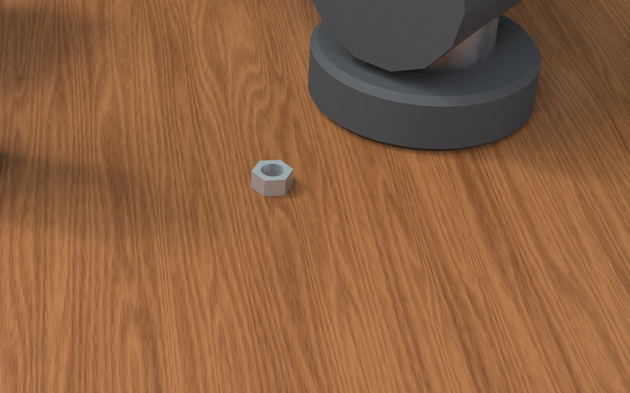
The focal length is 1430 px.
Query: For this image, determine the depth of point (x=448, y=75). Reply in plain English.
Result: It's roughly 79.3 centimetres from the lens.
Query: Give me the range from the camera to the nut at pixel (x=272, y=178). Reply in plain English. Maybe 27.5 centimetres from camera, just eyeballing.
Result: 74.2 centimetres.
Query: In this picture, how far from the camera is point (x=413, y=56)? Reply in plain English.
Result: I'd estimate 76.3 centimetres.
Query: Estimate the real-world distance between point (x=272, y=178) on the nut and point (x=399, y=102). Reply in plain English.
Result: approx 8.5 centimetres
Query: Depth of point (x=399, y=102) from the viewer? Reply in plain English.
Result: Somewhere near 77.3 centimetres.
